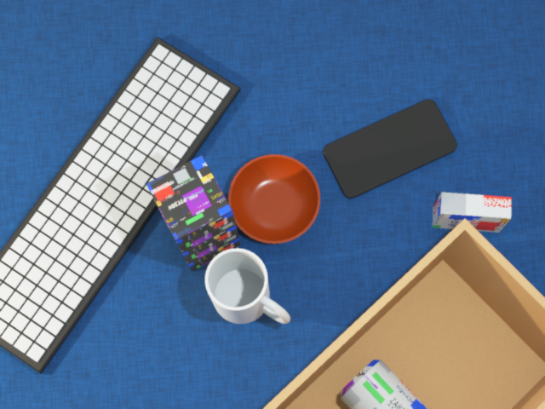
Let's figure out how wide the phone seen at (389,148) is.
Roughly 0.08 meters
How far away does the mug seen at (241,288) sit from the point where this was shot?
Roughly 1.26 meters
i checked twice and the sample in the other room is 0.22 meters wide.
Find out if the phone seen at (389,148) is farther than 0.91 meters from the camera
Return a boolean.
True
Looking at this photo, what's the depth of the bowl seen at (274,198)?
Roughly 1.28 meters
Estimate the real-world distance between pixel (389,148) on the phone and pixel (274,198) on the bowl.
Roughly 0.16 meters
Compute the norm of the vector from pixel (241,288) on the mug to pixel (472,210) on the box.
Roughly 0.29 meters
